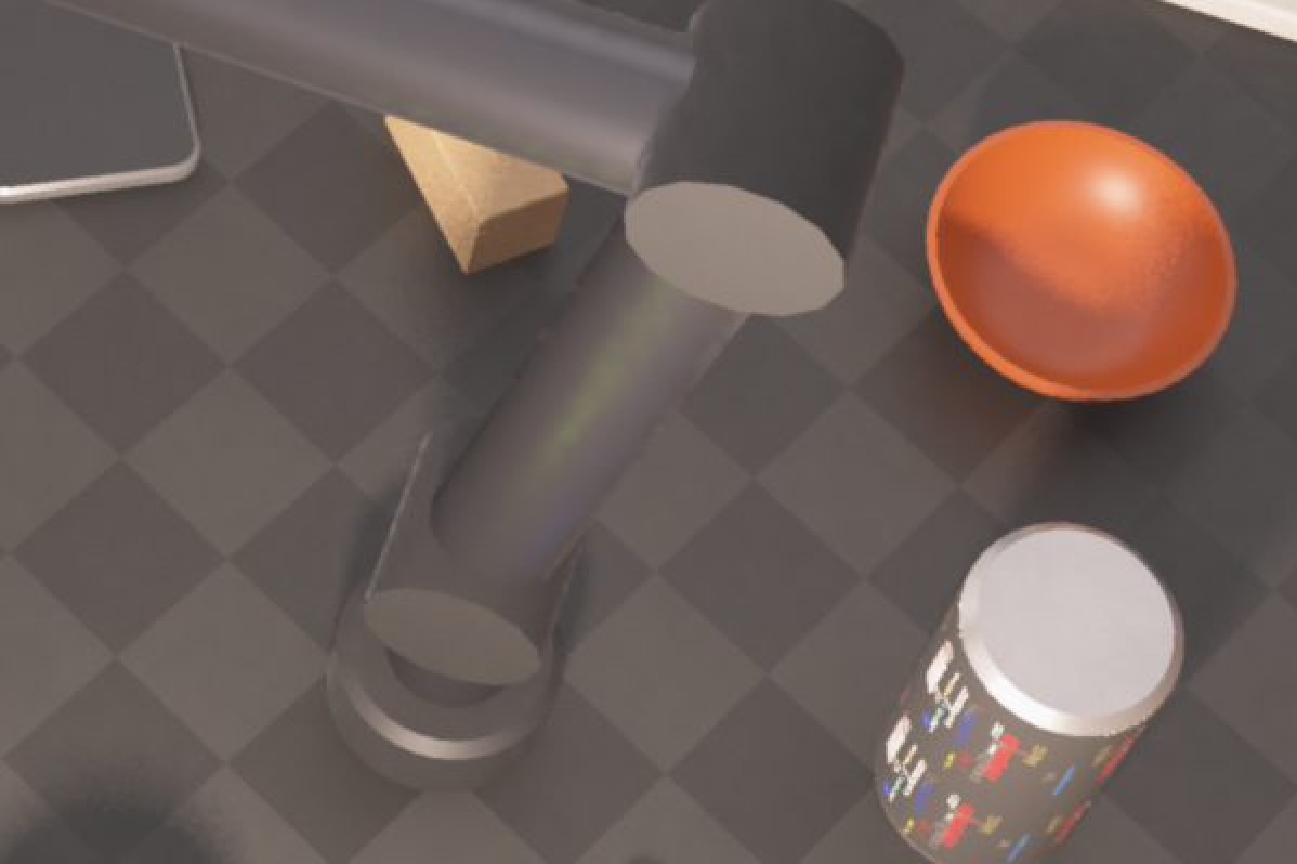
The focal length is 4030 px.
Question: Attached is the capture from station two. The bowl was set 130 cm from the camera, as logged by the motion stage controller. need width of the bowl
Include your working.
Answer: Depth = 130.0 cm (from the question)
Edges: (968, 150), (1189, 370)
Span in the image = √((1189 - 968)² + (370 - 150)²) = 312 px
True span = depth × span in the image / focal length = 130.0 × 312 / 4030 = 10.1 cm
